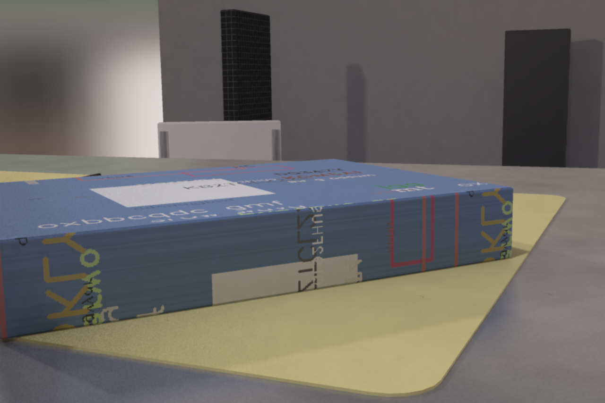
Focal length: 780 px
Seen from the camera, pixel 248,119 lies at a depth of 345.5 cm.
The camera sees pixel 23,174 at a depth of 69.4 cm.
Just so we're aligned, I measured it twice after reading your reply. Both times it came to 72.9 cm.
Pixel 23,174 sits 72.9 cm from the camera.
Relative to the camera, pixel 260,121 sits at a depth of 281.7 cm.
